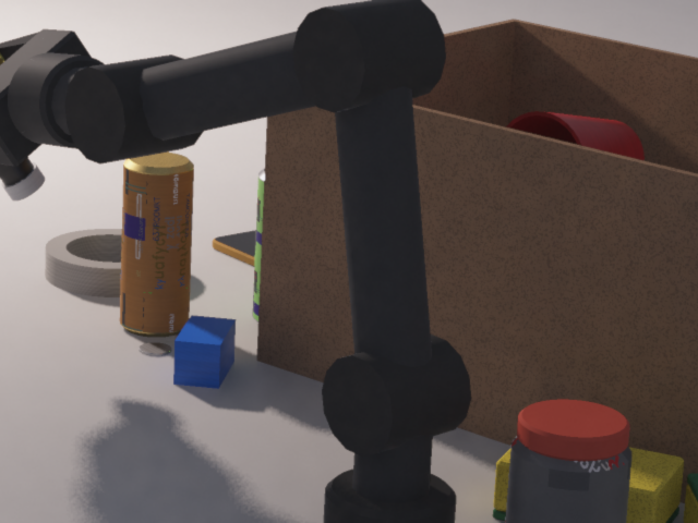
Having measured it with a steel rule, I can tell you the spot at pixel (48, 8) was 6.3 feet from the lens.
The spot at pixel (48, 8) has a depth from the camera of 6.3 feet.
